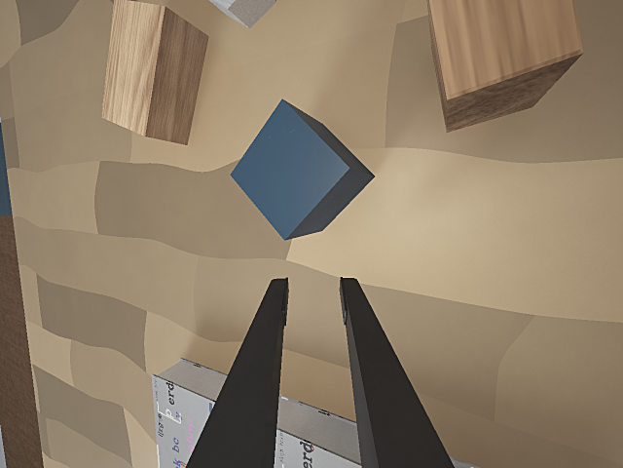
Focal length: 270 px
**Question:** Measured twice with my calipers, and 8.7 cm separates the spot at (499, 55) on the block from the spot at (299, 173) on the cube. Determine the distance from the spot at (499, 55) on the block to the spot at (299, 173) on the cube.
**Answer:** 8.7 cm

